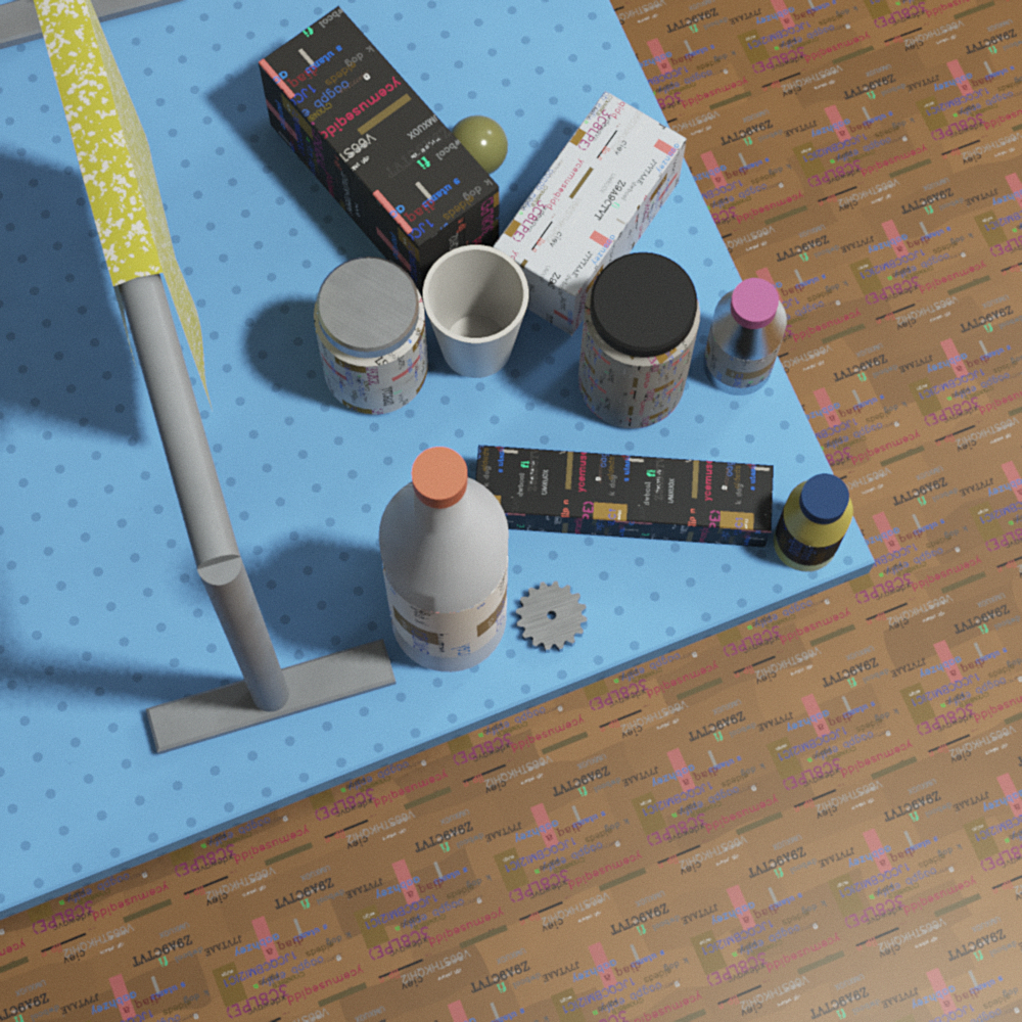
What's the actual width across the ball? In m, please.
0.04 m.
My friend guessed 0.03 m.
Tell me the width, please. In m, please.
0.04 m.
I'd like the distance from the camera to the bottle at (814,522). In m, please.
1.49 m.
